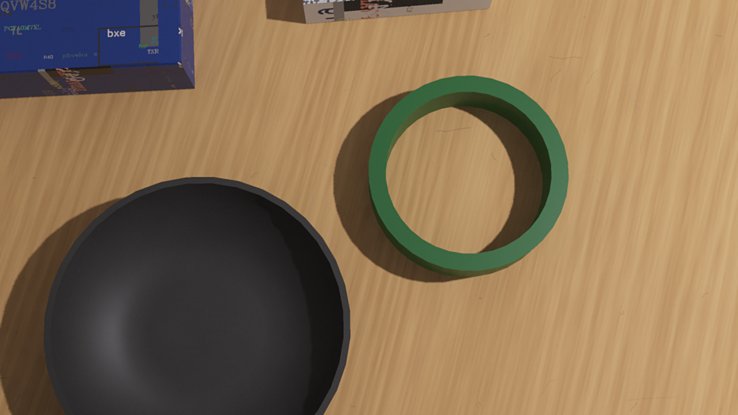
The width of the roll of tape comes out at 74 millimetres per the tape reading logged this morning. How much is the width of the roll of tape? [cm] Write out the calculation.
True size ≈ 7.4 cm (given)
So the width is 7.4 cm.
